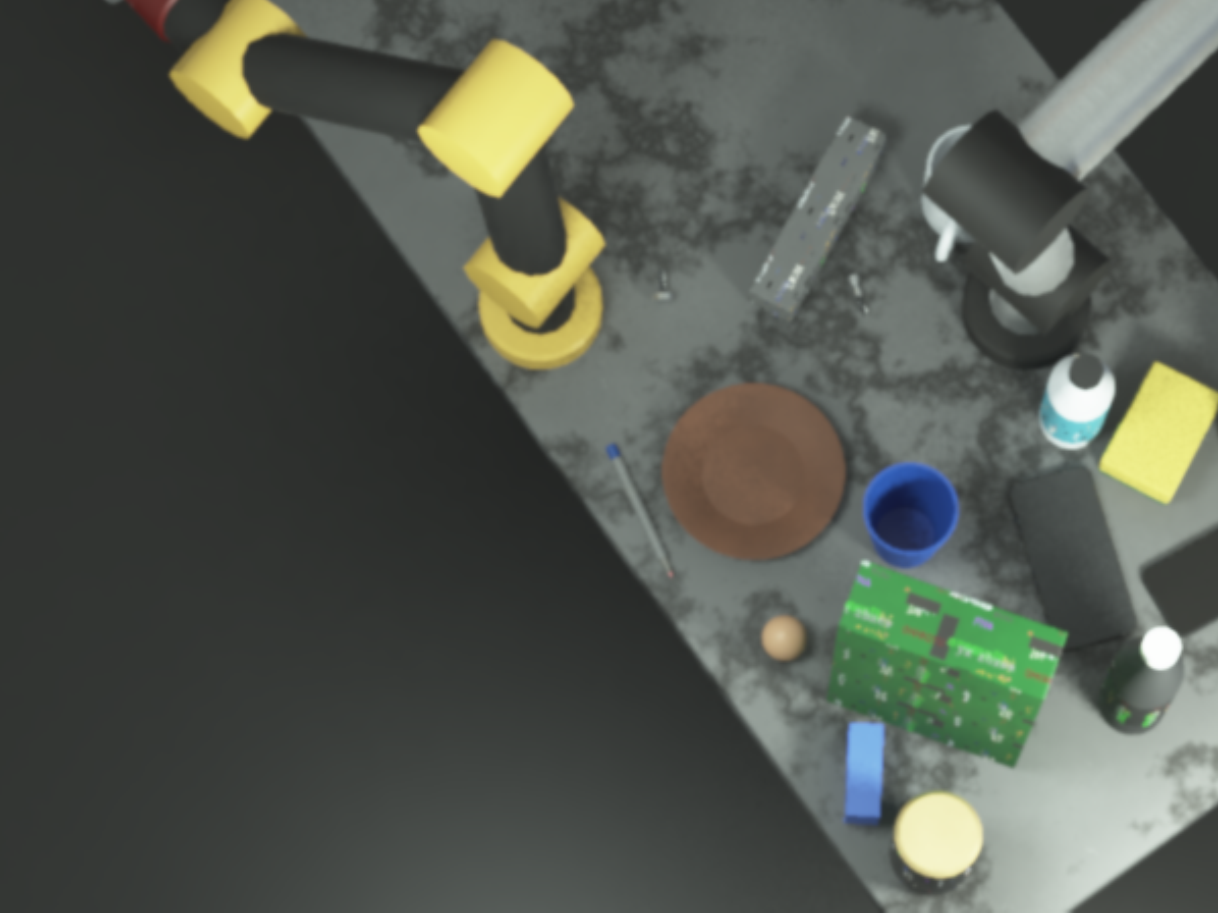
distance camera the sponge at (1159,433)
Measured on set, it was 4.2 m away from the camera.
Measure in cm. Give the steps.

Distance = 420.0 cm (as stated)
So the depth is 420.0 cm.
